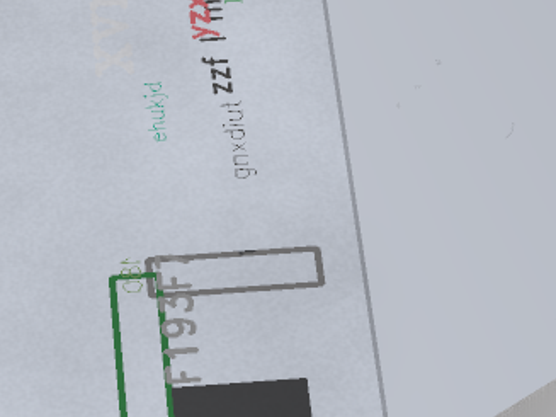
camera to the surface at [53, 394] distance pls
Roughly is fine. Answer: Approximately 44 cm
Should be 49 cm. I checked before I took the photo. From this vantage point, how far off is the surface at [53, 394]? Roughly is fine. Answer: 49 cm
